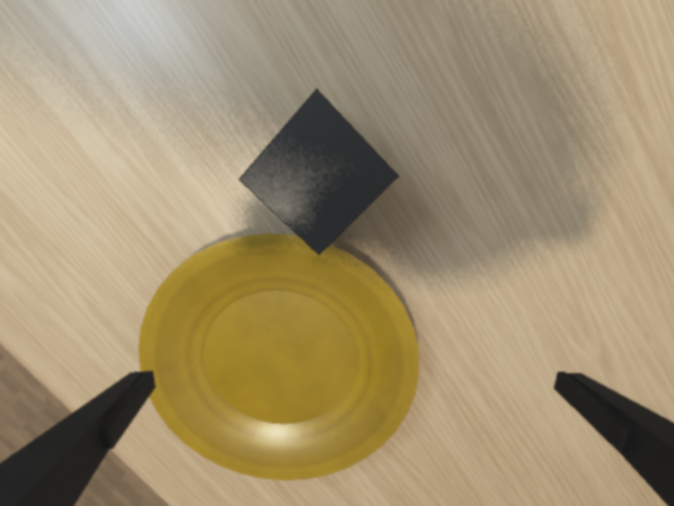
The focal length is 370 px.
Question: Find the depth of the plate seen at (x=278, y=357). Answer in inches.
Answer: 9.3 inches

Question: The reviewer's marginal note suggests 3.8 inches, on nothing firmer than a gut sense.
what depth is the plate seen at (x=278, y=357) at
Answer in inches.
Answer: 9.3 inches

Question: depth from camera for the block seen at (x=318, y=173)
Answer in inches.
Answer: 6.4 inches

